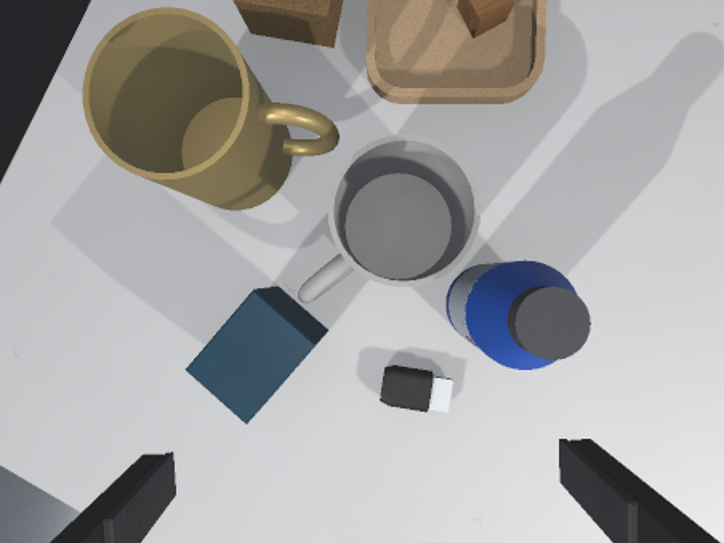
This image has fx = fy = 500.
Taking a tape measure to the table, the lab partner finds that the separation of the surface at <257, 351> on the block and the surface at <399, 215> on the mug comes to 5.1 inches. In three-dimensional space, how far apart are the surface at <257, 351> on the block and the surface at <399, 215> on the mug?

5.1 inches

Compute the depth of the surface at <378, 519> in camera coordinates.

13.1 inches

